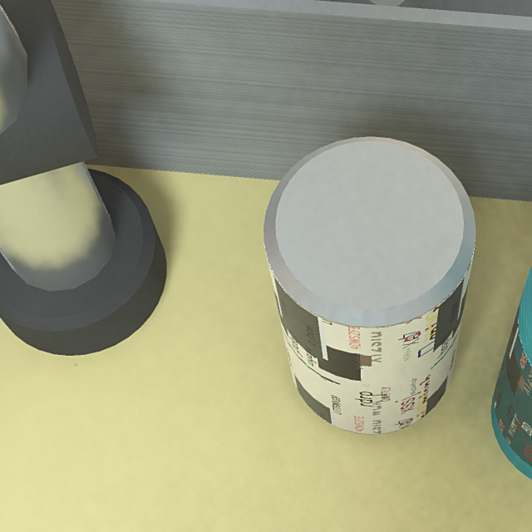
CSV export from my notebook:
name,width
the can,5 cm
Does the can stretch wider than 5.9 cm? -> nope
